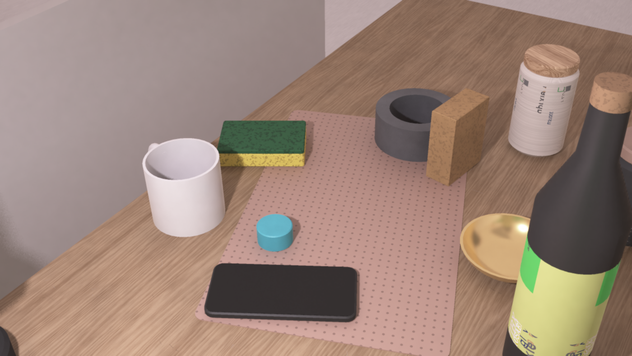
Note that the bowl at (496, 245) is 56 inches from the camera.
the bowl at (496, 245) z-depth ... 56 inches
